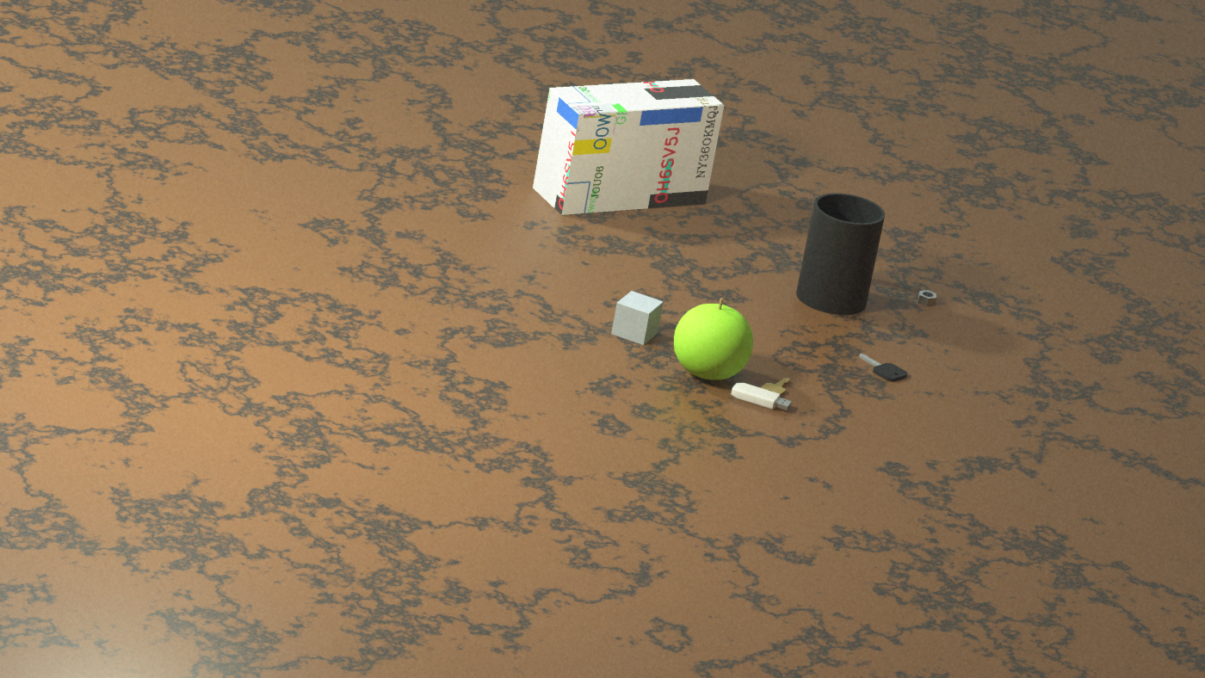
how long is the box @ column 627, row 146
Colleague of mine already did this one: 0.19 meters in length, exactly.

0.19 meters

